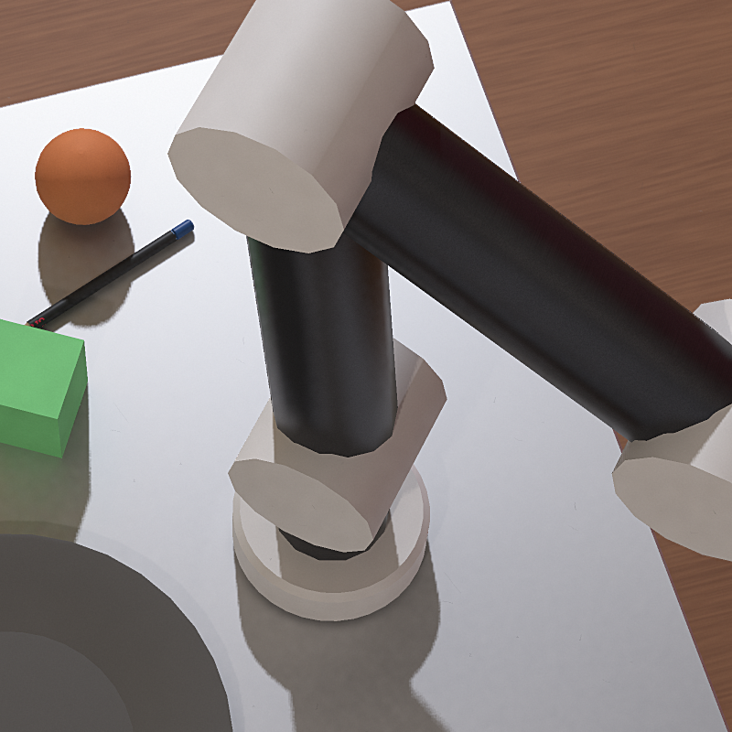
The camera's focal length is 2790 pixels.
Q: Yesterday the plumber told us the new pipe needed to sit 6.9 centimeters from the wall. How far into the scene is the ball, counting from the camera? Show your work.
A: Real size ≈ 5.5 cm
Opposite edges: (35, 176), (130, 176)
Apparent size = 130 − 35 = 95 px
Distance = focal length × real size ÷ apparent size = 2790 × 5.5 ÷ 95 = 161.5 cm
